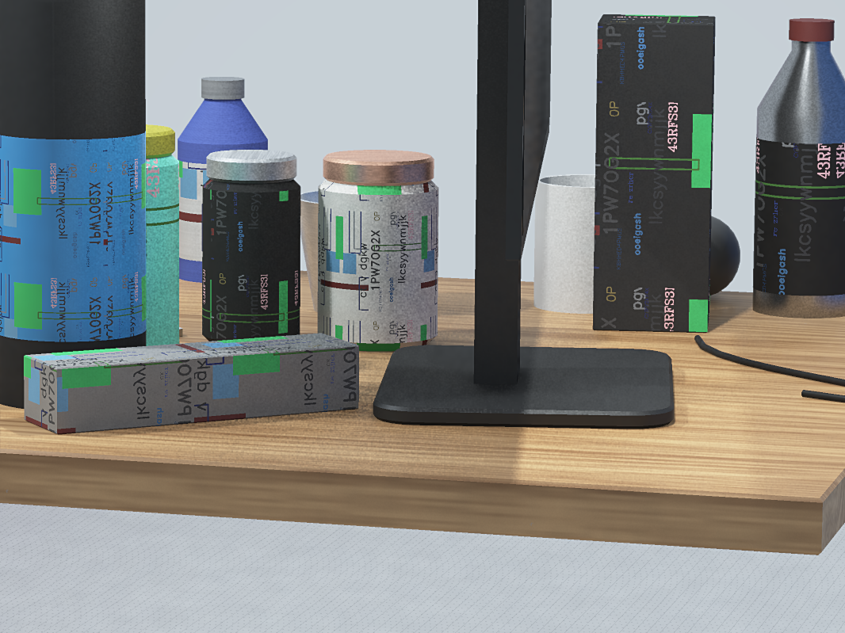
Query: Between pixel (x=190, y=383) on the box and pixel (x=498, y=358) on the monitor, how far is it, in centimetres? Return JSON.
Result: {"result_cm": 19}
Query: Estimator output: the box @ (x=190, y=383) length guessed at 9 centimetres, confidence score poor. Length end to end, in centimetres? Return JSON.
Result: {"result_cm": 19}
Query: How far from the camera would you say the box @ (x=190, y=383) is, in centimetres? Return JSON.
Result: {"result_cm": 220}
